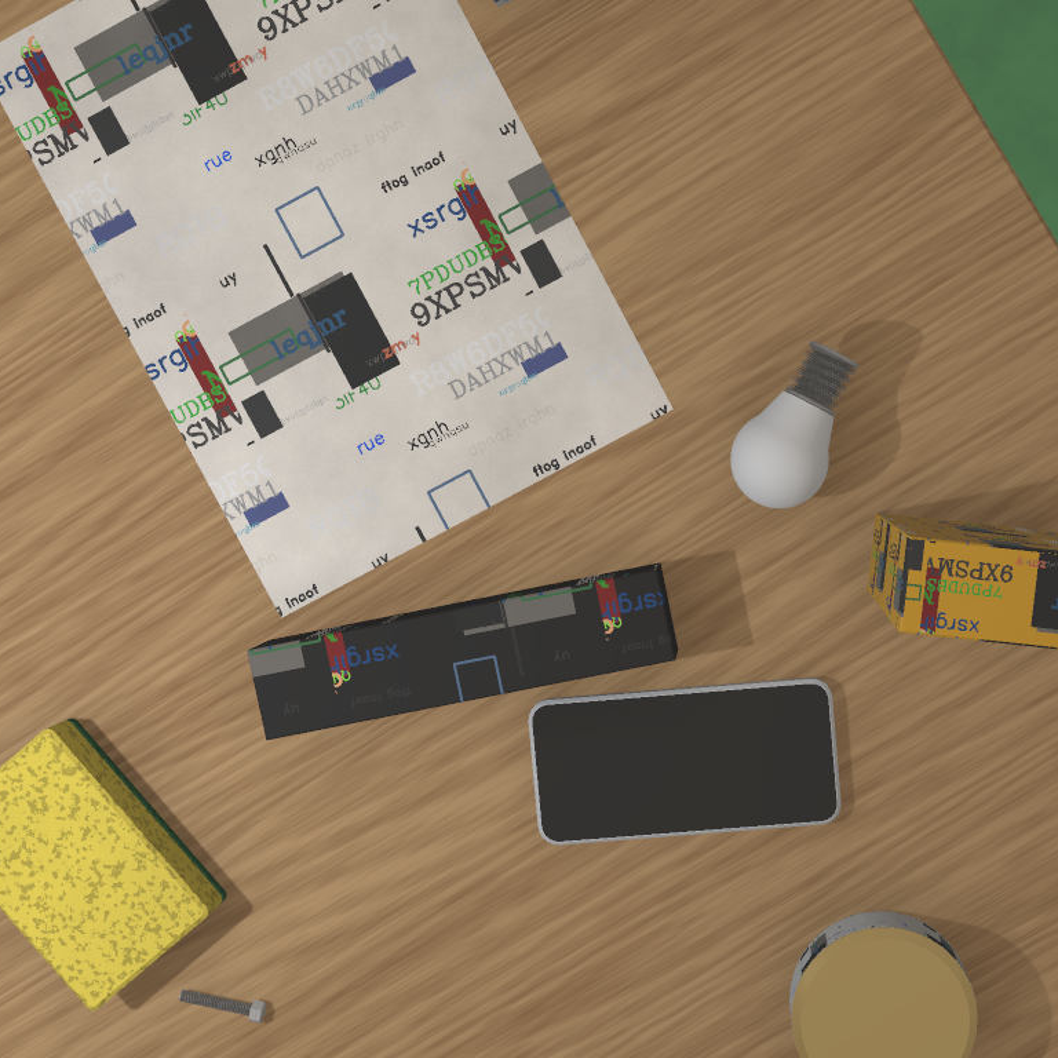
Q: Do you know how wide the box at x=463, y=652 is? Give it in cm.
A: 4.4
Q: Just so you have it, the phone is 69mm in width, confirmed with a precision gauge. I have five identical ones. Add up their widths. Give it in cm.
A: 34.5
